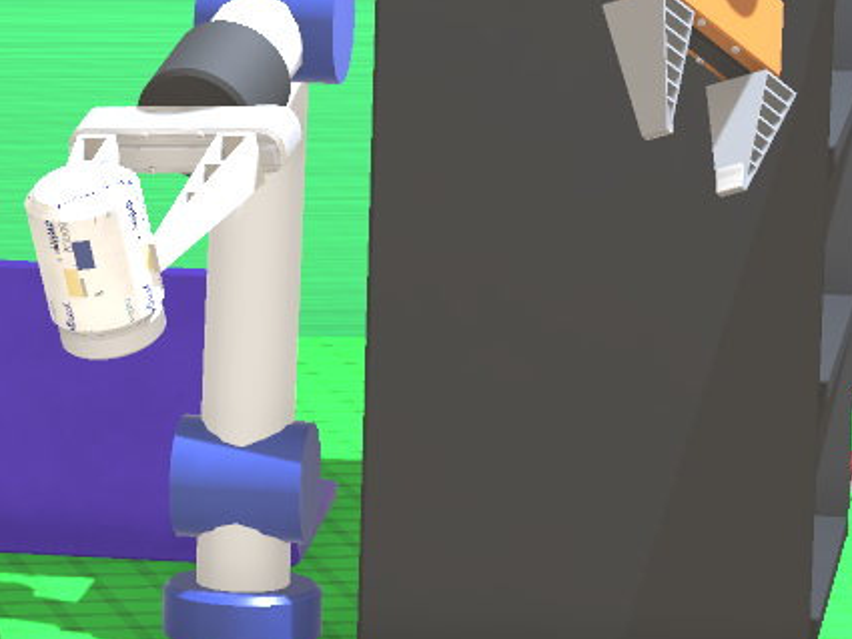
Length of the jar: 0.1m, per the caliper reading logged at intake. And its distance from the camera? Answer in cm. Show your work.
True size ≈ 10.0 cm, as given
Edge pixels: (75, 165), (119, 354)
Size in the image = √((119 − 75)² + (354 − 165)²) = 194 px
Focal length ≈ 6490 px
Depth = focal length × true size ÷ size in the image = 6490 × 10.0 ÷ 194 = 334.5 cm
